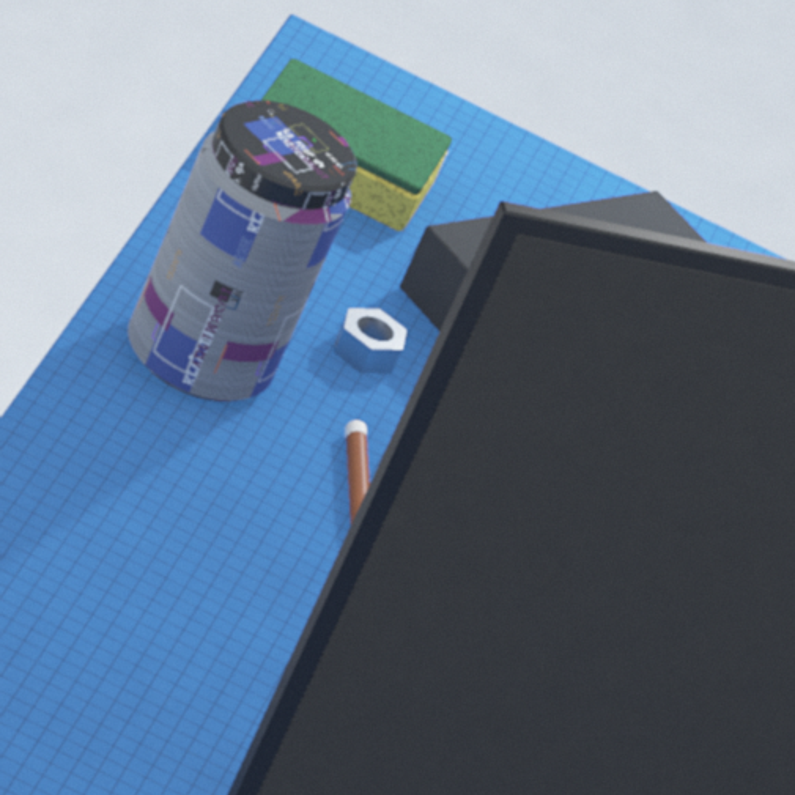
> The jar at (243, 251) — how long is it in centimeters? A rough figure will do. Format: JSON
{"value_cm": 15}
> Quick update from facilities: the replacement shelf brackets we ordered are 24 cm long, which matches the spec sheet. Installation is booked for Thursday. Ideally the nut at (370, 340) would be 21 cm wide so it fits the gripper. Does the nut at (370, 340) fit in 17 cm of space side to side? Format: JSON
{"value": true}
